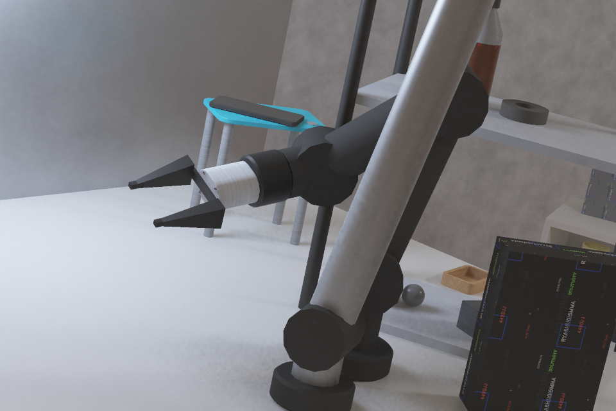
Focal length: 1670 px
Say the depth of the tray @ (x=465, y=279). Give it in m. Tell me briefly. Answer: 2.75 meters or so.
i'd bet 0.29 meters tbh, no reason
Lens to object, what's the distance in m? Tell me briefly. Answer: Depth: 2.75 meters.
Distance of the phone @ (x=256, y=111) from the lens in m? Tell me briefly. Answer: Around 2.7 meters.
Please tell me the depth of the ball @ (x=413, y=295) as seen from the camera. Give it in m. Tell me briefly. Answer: 2.51 meters or so.
